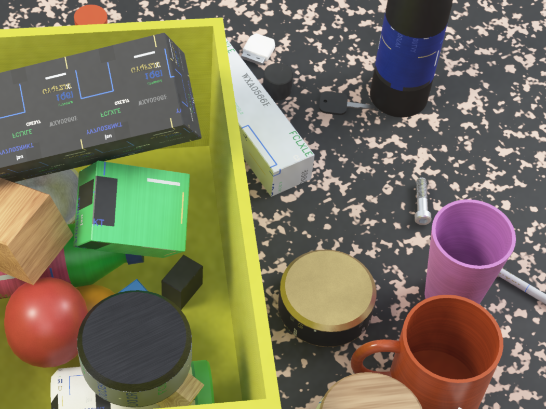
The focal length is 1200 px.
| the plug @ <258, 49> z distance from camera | 126 cm. |
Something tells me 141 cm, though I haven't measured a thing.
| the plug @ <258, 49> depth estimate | 126 cm. |
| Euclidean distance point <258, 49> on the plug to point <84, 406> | 47 cm. |
